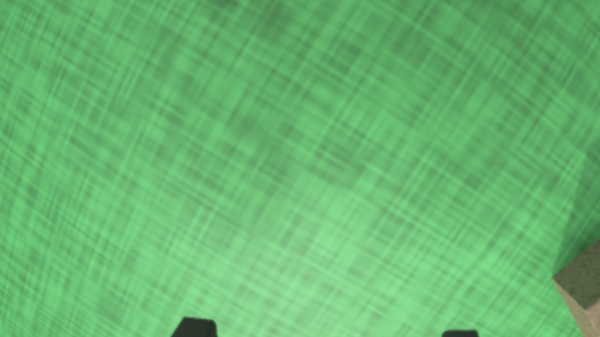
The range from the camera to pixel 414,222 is 15 centimetres.
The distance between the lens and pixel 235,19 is 15 centimetres.
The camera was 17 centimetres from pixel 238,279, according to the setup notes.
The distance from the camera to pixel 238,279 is 17 centimetres.
